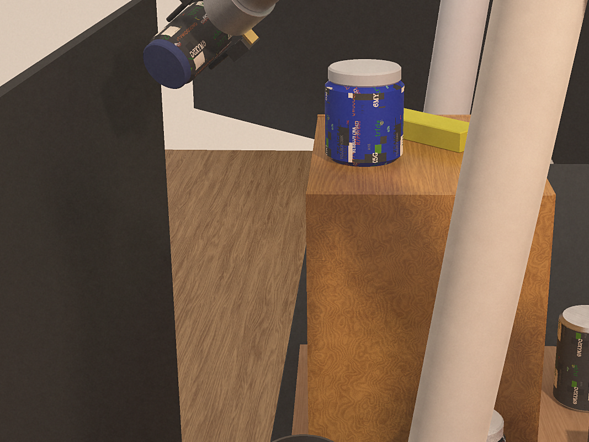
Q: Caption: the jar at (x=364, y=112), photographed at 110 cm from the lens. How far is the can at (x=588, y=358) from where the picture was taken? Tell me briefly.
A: It's 123.3 cm away.
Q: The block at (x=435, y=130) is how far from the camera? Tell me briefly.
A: The depth is 118.6 cm.
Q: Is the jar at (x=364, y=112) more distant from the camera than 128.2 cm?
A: no
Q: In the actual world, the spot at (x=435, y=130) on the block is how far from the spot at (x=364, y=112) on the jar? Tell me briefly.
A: 12.2 cm
